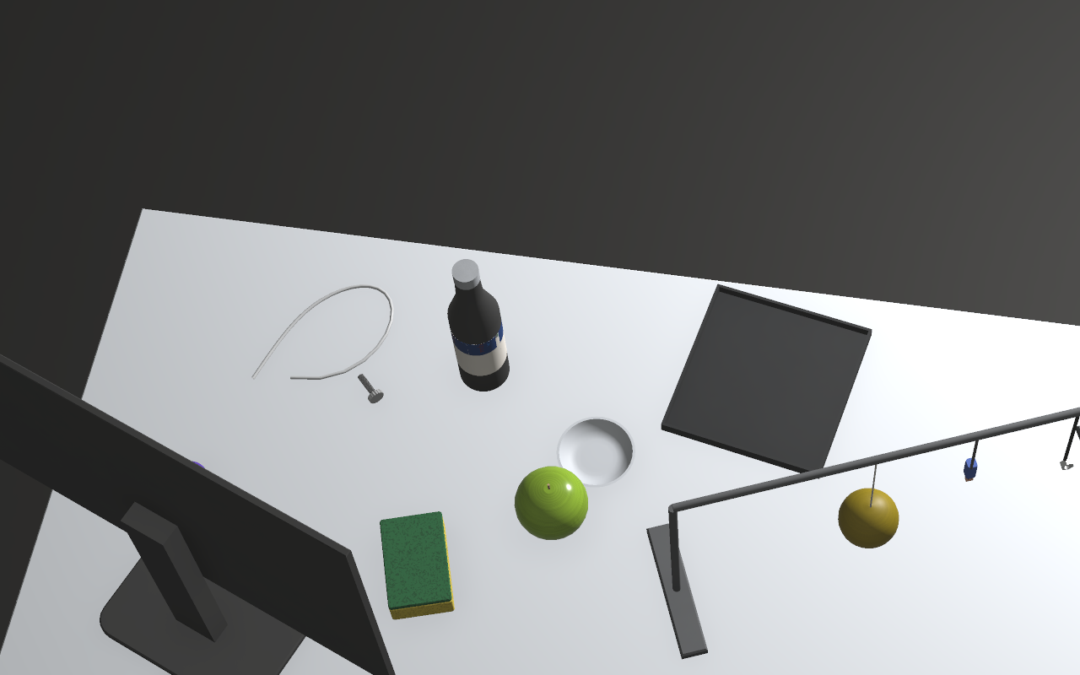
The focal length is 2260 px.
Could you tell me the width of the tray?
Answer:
I'd estimate 0.19 m.
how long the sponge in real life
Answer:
I'd put the sponge at 0.12 m.
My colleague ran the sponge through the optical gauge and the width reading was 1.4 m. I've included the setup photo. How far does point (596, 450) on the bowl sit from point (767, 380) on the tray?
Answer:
About 0.22 m, straight-line.
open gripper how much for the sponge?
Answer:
It looks closer to 0.07 m, so I'd double-check that 1.4 m.
